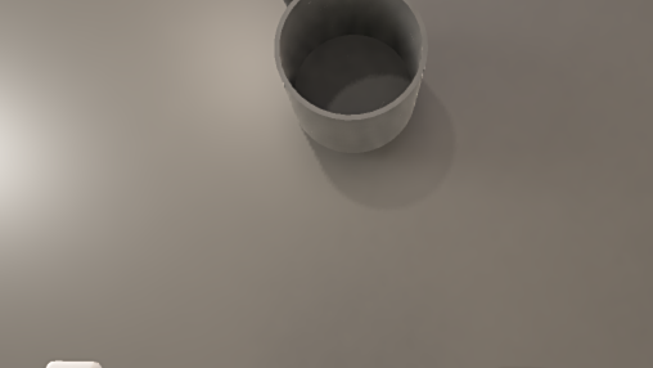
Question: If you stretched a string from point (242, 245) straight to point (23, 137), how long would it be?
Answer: 17.4 centimeters

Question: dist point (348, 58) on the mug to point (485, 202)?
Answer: 13.7 centimeters

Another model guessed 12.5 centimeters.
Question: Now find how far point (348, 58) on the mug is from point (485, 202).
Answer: 13.7 centimeters

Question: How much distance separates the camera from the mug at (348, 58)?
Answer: 40.7 centimeters

